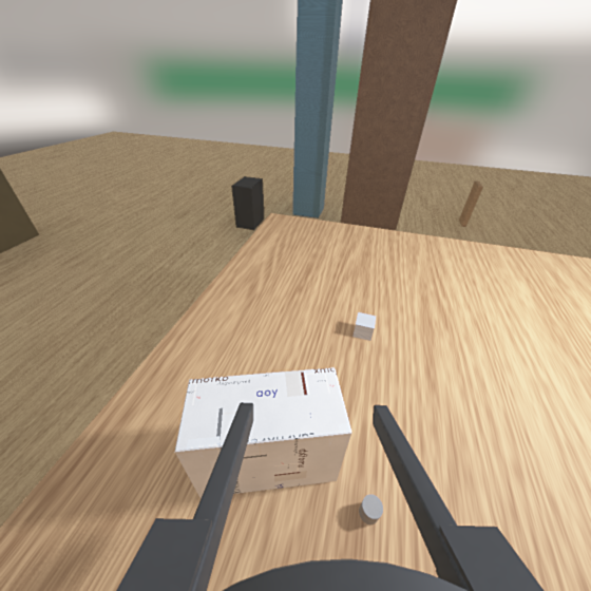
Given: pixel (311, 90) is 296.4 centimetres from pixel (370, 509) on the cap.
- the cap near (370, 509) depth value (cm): 31.3
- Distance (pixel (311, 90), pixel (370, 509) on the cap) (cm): 296.4
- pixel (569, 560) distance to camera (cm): 30.3
